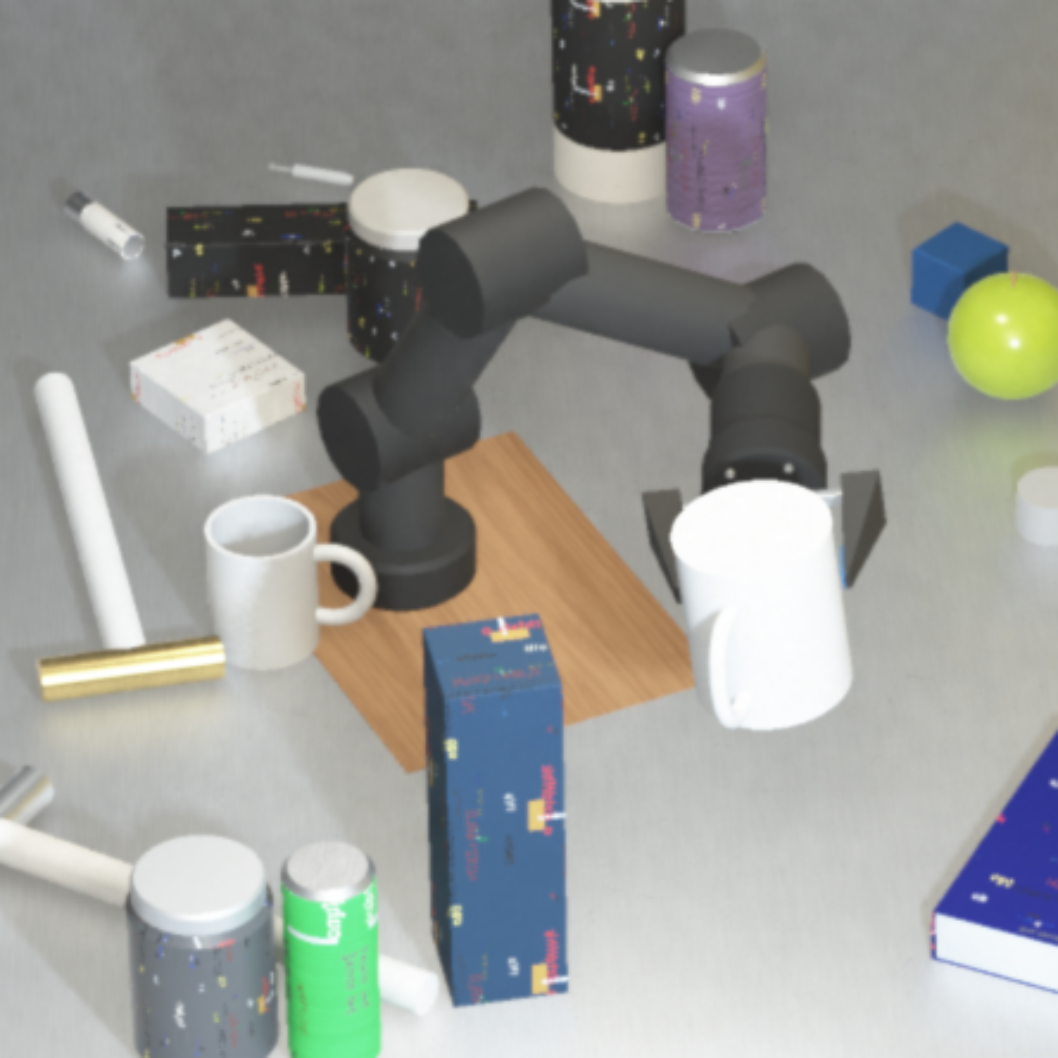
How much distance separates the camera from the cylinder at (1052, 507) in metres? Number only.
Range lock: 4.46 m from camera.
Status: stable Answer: 4.46
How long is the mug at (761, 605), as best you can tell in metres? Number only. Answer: 0.13
